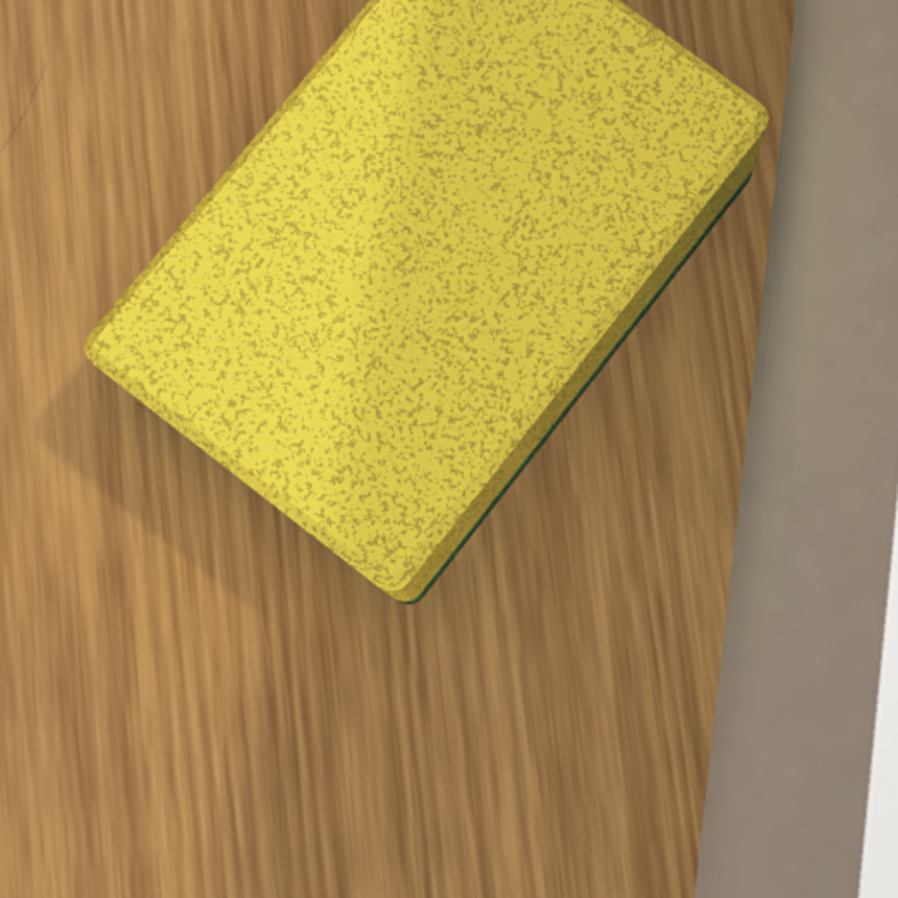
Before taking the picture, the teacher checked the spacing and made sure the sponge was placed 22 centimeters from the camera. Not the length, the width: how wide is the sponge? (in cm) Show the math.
Distance from the camera = 22.0 cm (given)
Endpoints: (274, 114), (600, 370)
Size in the image = √((600 − 274)² + (370 − 114)²) = 415 px
Focal length ≈ 1790 px
Physical size = distance from the camera × size in the image ÷ focal length = 22.0 × 415 ÷ 1790 = 5.1 cm
